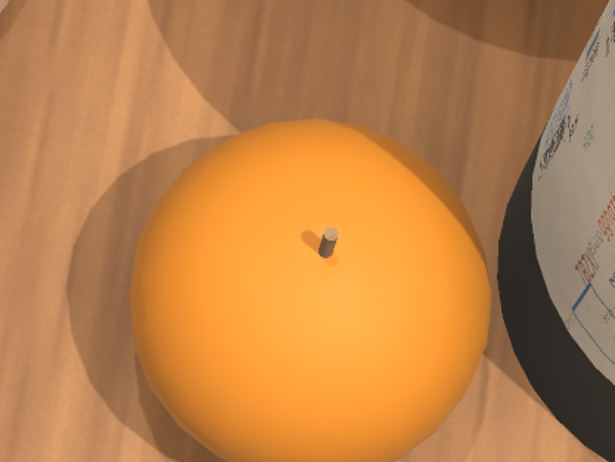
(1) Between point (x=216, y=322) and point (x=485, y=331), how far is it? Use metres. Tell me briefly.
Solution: It's about 0.052 m.
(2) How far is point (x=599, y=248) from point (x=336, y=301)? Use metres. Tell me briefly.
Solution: ~0.046 m
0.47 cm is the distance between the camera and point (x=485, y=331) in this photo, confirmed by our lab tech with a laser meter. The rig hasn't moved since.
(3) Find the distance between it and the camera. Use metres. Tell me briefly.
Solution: That 0.47 cm doesn't fit this picture. I'd estimate 0.475 m.
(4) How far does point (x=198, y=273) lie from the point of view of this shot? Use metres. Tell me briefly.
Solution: Around 0.456 m.
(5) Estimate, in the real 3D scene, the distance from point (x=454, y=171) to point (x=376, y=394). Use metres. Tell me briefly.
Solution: They're about 0.081 m apart.
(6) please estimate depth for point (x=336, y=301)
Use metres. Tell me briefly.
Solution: The camera is 0.451 m from point (x=336, y=301).
